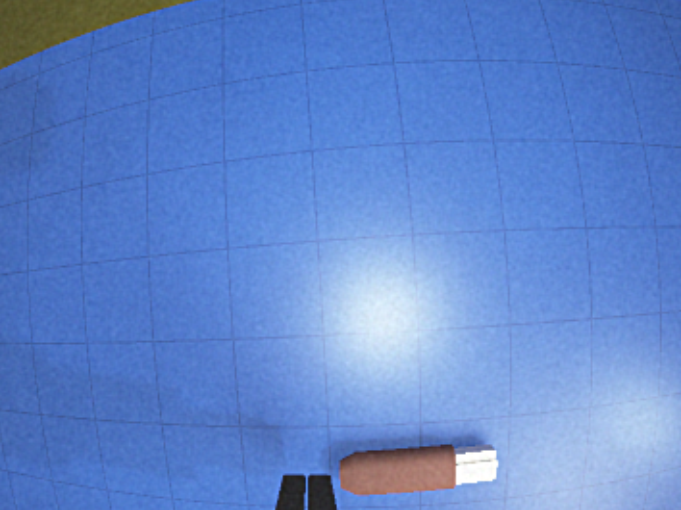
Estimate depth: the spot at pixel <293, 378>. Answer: 159 millimeters
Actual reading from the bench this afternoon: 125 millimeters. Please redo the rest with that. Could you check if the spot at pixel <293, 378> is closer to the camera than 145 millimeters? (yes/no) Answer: yes
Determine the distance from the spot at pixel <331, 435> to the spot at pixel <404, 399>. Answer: 24 millimeters
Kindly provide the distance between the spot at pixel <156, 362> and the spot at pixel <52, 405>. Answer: 50 millimeters
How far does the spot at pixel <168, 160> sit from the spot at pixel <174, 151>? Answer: 4 millimeters
